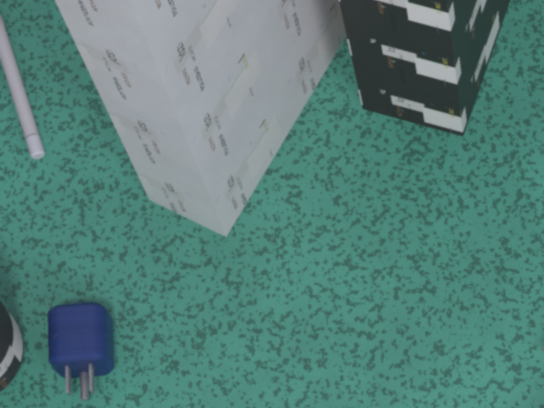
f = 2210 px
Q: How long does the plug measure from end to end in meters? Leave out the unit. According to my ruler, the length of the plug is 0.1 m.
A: 0.1
